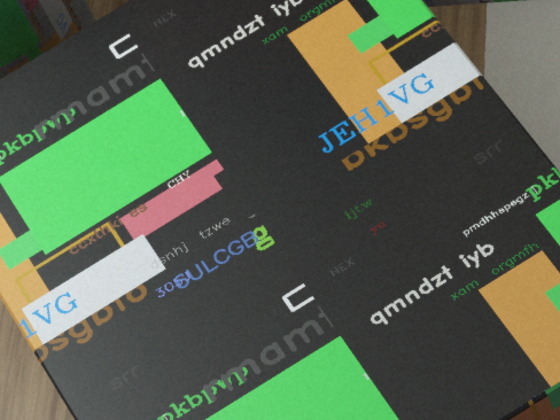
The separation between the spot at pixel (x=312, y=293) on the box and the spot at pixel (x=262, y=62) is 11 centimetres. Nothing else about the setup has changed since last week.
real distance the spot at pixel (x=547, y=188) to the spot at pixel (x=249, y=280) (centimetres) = 11
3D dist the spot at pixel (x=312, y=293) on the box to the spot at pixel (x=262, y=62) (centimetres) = 11
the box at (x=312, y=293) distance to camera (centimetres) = 119
